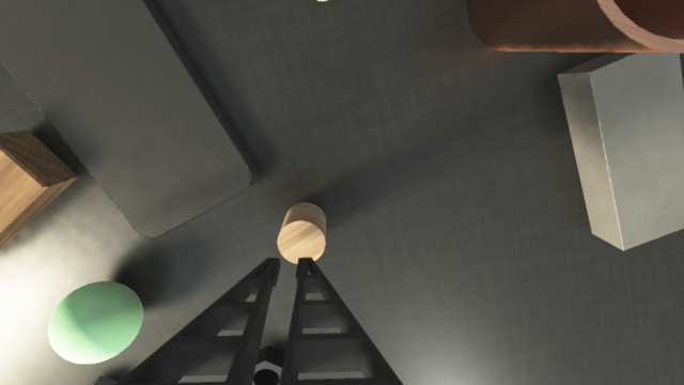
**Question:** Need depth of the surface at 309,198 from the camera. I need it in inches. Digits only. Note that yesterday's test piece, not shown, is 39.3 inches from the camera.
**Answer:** 7.6

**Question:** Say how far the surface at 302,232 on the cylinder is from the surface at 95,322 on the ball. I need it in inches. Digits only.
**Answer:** 4.5

